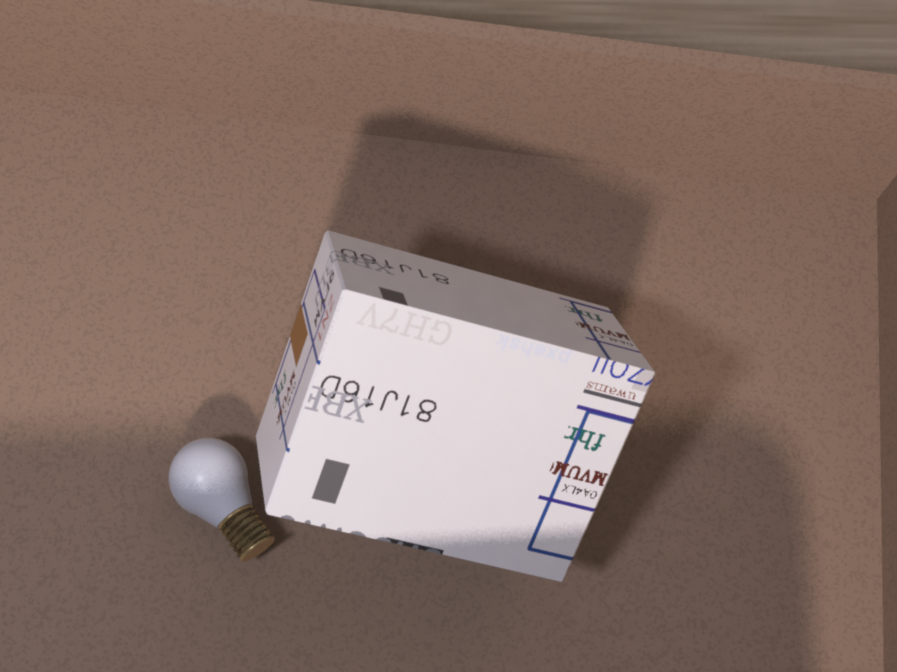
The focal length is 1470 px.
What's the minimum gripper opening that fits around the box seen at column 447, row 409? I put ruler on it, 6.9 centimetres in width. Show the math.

Physical span ≈ 6.9 cm, as given
There's nothing to calculate: the width is 6.9 cm.
